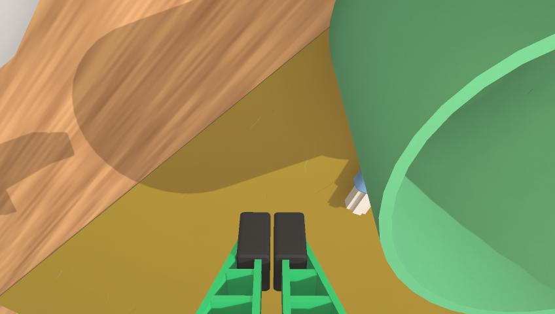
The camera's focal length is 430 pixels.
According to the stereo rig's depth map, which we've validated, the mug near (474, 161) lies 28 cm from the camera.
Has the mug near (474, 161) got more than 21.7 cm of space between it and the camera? yes
